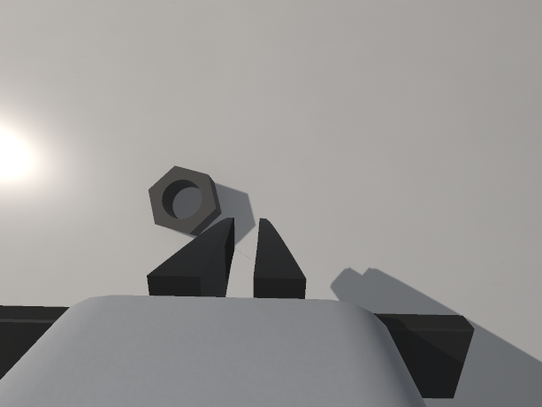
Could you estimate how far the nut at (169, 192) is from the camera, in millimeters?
about 199 mm
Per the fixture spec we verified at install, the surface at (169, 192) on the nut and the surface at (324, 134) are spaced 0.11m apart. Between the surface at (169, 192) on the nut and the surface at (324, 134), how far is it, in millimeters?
110 mm
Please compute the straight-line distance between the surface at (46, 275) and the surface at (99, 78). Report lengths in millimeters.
about 140 mm
